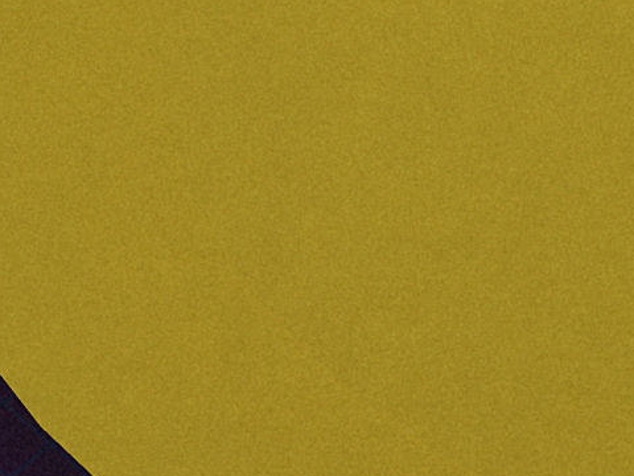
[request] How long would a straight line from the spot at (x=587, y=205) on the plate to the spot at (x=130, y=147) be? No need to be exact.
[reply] approx. 0.08 metres
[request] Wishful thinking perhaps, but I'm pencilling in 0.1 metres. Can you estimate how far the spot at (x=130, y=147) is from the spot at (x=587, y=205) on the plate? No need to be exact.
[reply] approx. 0.08 metres
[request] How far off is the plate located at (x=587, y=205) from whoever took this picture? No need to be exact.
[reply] approx. 0.38 metres
